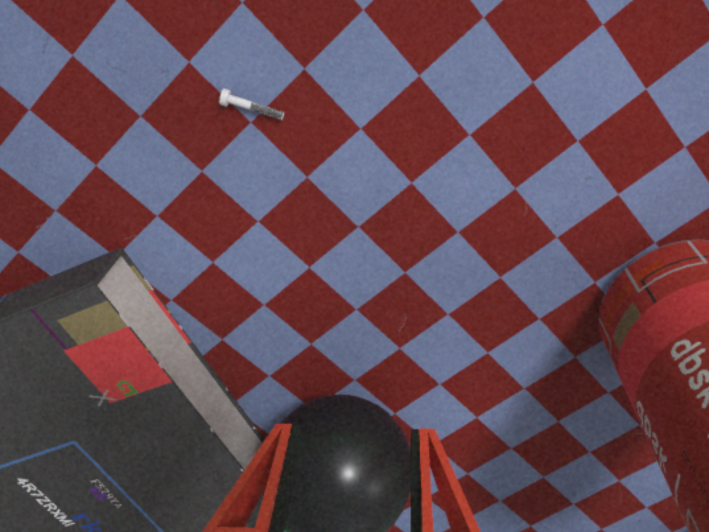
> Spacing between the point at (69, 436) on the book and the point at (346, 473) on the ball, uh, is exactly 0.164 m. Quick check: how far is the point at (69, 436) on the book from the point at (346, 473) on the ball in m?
0.164
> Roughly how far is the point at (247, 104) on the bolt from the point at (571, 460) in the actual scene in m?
0.295
